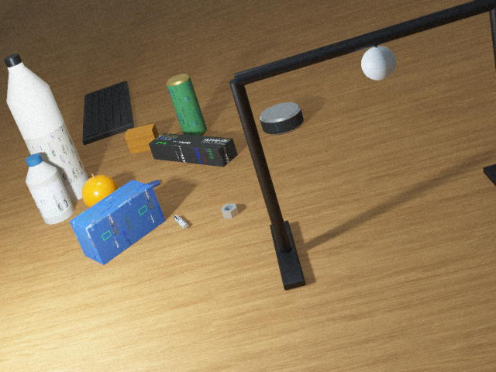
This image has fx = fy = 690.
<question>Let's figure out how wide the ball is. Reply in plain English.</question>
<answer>The physical width of the ball comes out to 4.1 cm.</answer>
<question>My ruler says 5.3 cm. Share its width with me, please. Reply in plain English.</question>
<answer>Edge to edge, the ball spans 5.3 cm.</answer>
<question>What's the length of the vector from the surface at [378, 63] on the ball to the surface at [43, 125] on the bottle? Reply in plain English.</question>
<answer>Measured point to point, the surface at [378, 63] on the ball and the surface at [43, 125] on the bottle are 91.4 cm apart.</answer>
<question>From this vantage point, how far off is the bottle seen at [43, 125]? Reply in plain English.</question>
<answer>The depth at the bottle seen at [43, 125] is 174 cm.</answer>
